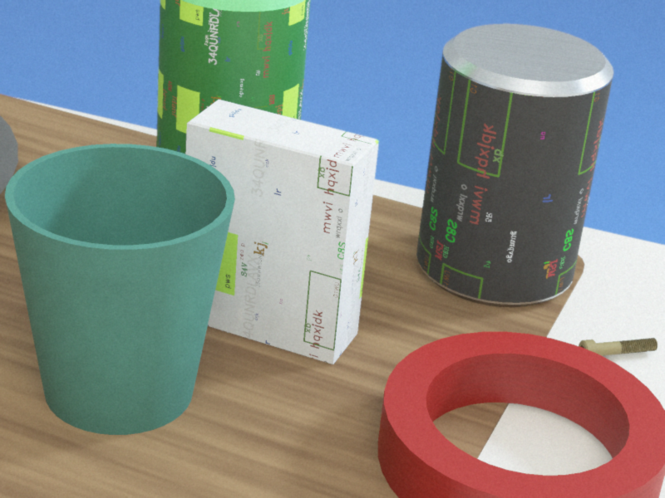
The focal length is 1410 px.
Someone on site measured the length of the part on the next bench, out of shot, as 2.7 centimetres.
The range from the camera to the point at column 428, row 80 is 246 centimetres.
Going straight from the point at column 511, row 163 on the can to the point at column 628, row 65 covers 208 centimetres.
